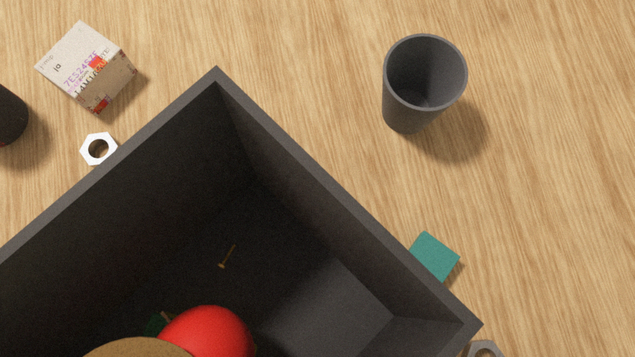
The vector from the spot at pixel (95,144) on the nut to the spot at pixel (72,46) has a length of 3.8 inches.
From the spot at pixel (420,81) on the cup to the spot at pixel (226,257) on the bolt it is 10.3 inches.
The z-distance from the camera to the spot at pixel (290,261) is 18.2 inches.
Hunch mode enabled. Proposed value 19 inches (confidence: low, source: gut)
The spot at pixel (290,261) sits 18.2 inches from the camera.
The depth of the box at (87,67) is 18.2 inches.
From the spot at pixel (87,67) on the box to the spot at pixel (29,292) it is 9.8 inches.
